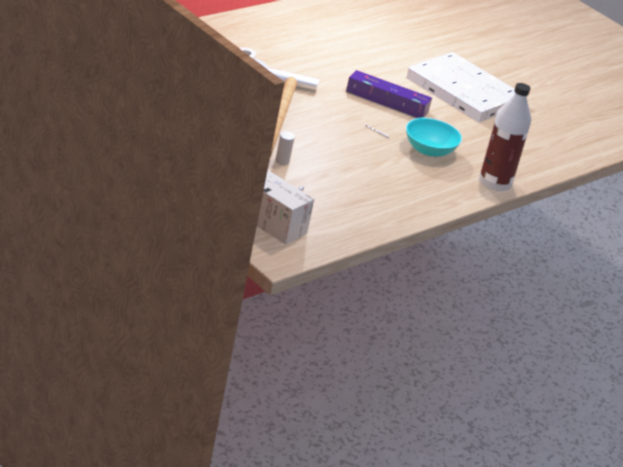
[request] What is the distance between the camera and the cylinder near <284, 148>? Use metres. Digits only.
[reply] 3.04
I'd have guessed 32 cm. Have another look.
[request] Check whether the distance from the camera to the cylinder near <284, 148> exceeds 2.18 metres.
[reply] yep
